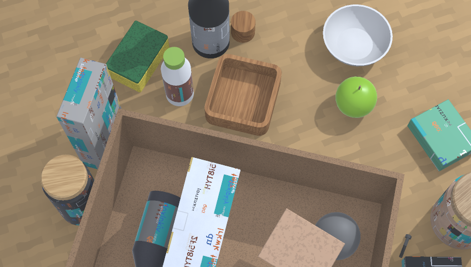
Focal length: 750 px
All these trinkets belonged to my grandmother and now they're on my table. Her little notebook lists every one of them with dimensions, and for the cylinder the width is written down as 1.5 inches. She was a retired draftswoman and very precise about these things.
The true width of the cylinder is 1.5 inches.
